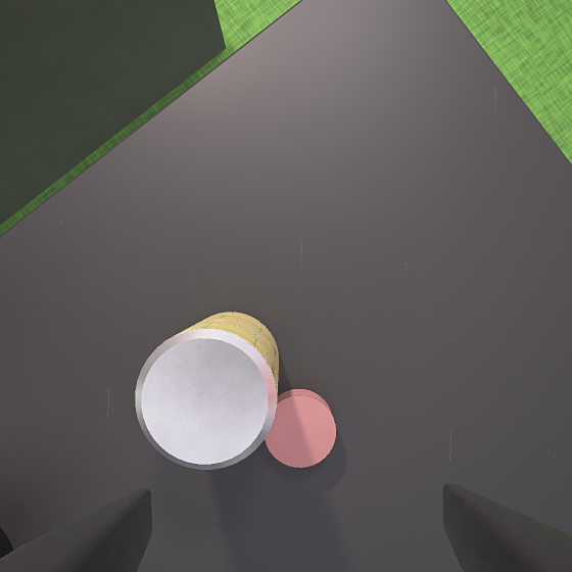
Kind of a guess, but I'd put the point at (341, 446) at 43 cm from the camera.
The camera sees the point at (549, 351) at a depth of 36 cm.
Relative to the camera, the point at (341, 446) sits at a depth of 36 cm.
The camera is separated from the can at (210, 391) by 23.7 cm.
